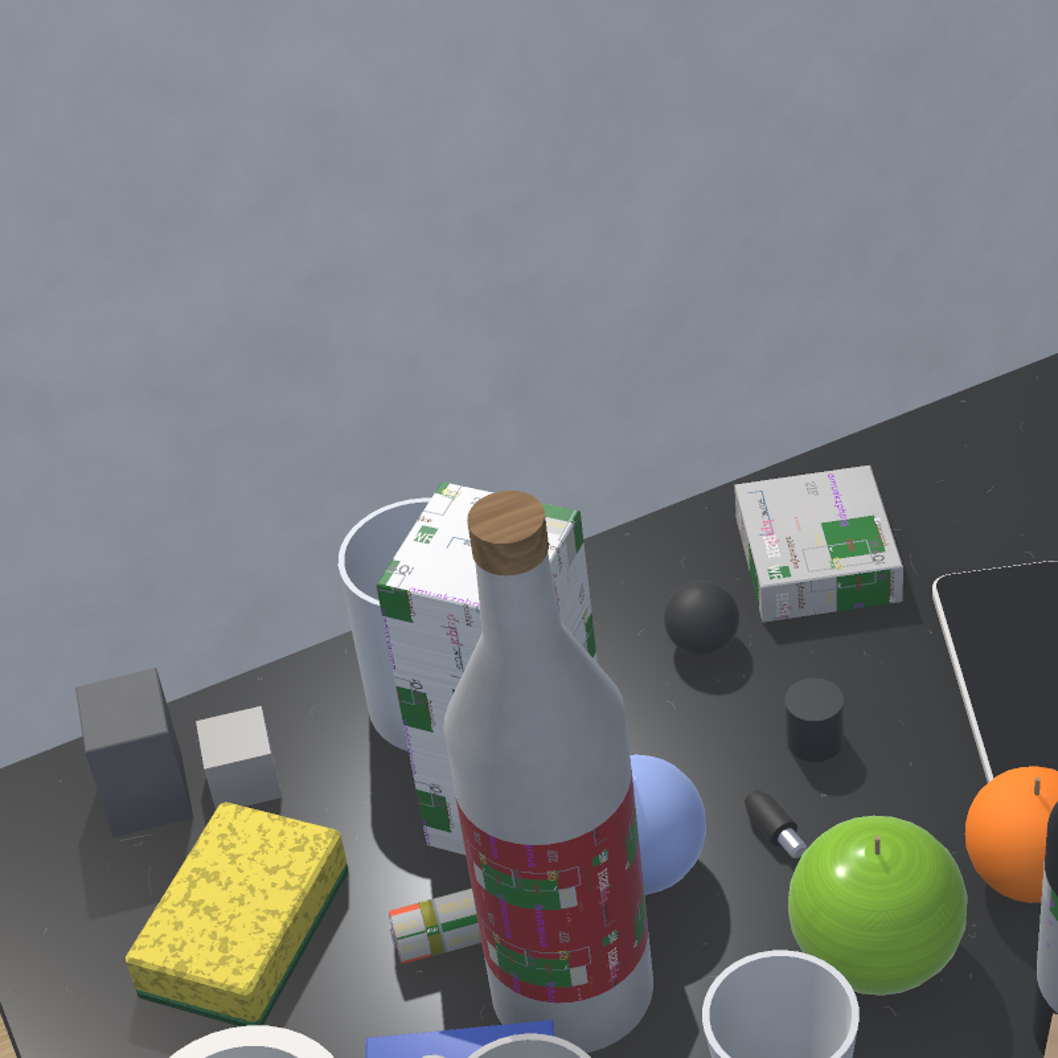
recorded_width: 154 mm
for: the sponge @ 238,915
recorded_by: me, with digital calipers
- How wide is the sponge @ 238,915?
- 154 mm
